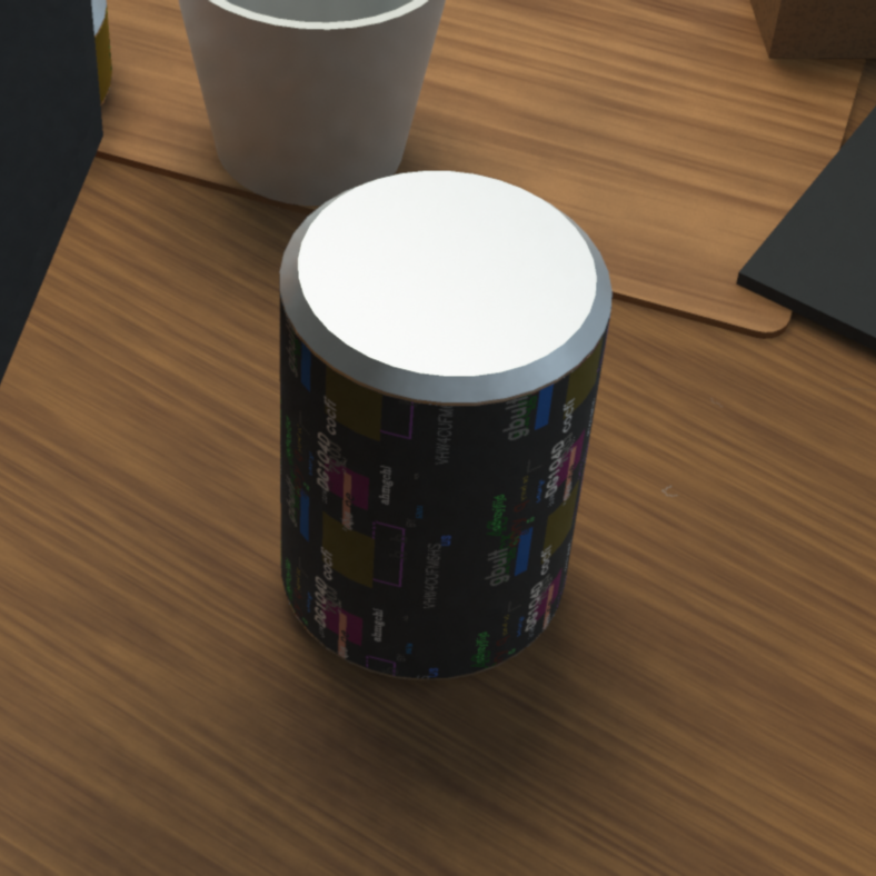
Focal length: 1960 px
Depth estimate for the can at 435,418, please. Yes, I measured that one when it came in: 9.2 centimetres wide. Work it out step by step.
True size = 9.2 cm, as given
Opposite edges: (280, 426), (590, 426)
Size in the image = 590 - 280 = 310 px
Distance from the camera = focal length × true size / size in the image = 1960 × 9.2 / 310 = 58.2 cm
